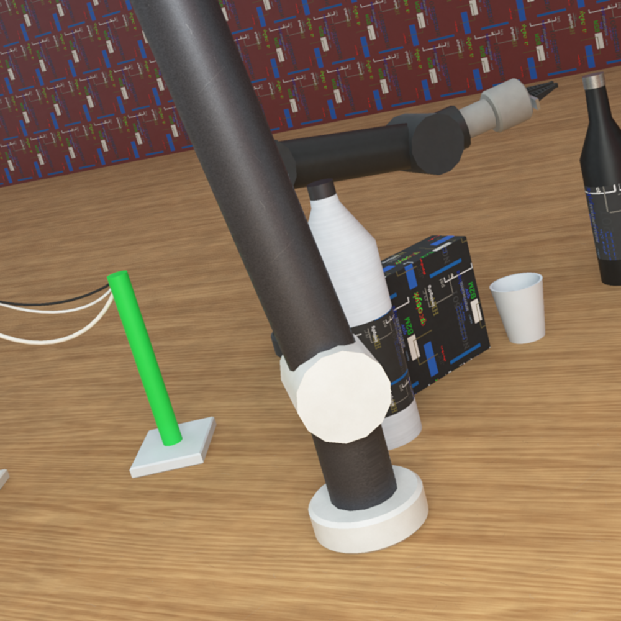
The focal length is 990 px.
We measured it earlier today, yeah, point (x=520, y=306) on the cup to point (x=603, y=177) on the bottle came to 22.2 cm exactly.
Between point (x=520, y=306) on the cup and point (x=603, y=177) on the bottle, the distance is 22.2 cm.
